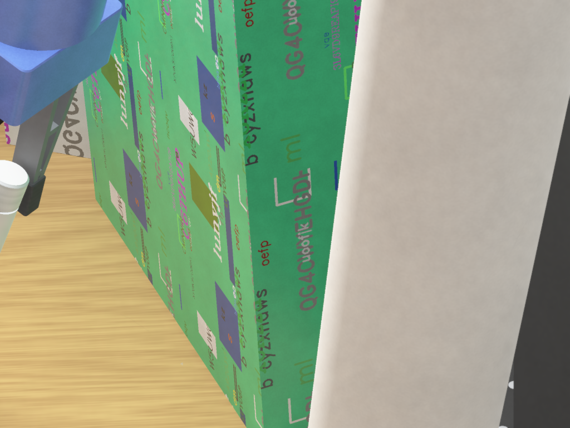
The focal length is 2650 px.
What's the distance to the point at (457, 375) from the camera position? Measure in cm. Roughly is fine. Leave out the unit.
70
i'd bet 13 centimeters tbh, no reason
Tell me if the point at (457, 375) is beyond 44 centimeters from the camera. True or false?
true
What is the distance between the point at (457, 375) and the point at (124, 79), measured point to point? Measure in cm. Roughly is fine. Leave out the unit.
54
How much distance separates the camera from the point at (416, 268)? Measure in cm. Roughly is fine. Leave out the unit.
67
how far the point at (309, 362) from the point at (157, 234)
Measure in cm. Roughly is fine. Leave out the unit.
13
